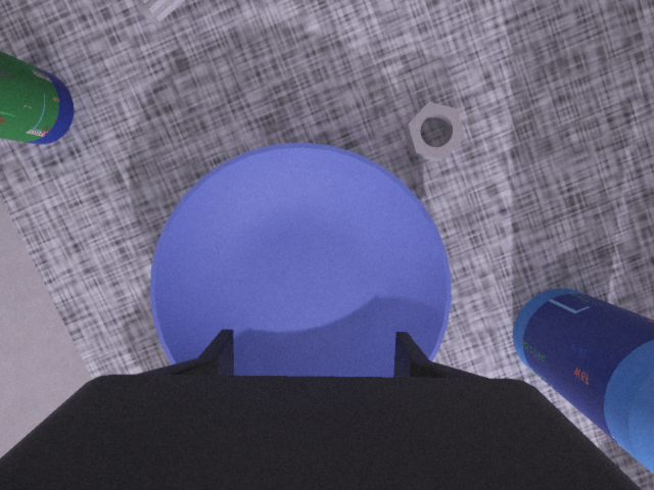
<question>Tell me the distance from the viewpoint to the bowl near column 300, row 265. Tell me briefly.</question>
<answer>It's 27.3 centimetres away.</answer>
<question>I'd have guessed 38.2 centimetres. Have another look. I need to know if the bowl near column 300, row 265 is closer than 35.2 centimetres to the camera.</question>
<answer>yep</answer>
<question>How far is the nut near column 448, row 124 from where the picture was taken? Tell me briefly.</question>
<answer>Approximately 25.4 centimetres.</answer>
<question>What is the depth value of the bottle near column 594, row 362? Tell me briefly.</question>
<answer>Its depth is about 20.1 centimetres.</answer>
